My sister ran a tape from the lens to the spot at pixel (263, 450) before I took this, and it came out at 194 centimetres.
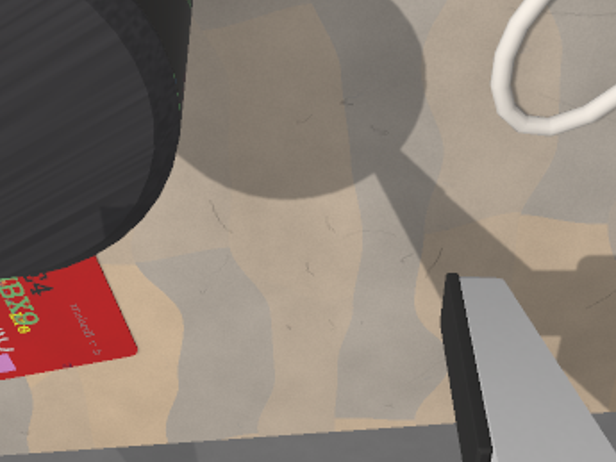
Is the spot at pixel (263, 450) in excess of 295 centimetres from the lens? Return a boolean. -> false
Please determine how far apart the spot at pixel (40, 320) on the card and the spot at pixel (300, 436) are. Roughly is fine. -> ~155 centimetres
